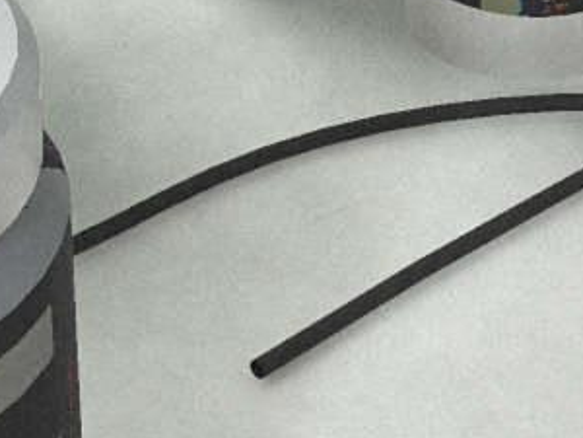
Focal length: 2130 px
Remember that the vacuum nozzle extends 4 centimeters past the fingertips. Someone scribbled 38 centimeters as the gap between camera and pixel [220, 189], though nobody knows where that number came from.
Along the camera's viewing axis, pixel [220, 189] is 39 centimeters out.
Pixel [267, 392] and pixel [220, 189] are 6 centimeters apart.
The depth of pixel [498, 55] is 42 centimeters.
